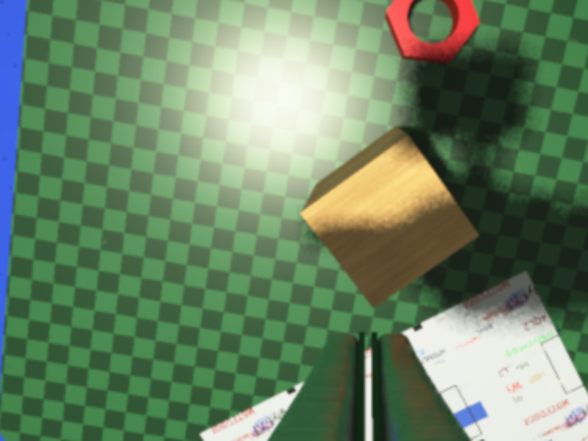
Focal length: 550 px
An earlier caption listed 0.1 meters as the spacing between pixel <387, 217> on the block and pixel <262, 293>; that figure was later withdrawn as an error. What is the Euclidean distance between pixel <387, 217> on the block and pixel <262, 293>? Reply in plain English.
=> Around 0.118 meters, point to point.
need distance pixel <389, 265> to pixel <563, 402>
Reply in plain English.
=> ~0.17 meters
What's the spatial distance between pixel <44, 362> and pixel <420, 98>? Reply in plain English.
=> About 0.257 meters, straight-line.
